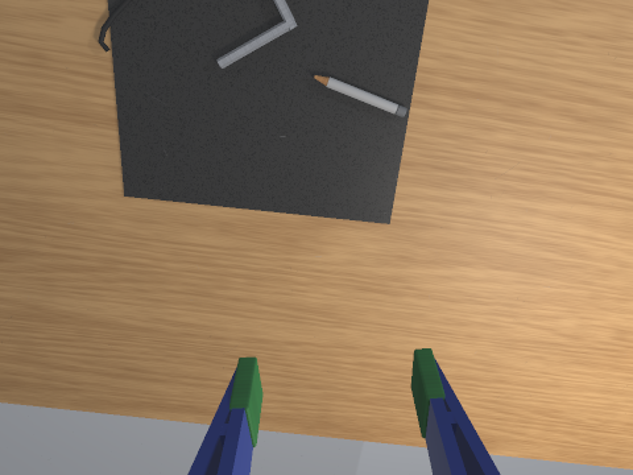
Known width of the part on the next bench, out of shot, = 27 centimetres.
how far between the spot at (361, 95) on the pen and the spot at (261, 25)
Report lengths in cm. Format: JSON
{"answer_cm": 10.1}
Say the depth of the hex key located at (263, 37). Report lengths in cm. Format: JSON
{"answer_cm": 36.7}
